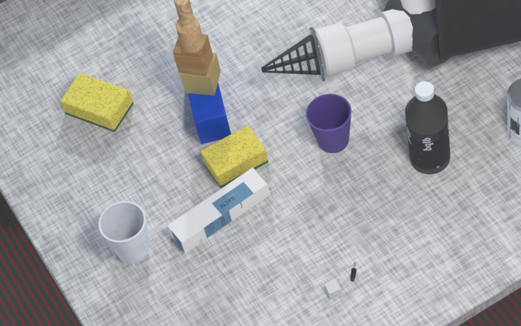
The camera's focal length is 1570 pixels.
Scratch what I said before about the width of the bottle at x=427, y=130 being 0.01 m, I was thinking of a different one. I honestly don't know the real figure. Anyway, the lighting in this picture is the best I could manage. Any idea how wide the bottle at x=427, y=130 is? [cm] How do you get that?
Depth ≈ 254.8 cm
Opposite edges: (406, 129), (448, 126)
Size in pixels = sqrt((448 - 406)^2 + (129 - 126)^2) = 42 px
Real size = depth * size in pixels / focal length = 254.8 * 42 / 1570 = 6.8 cm
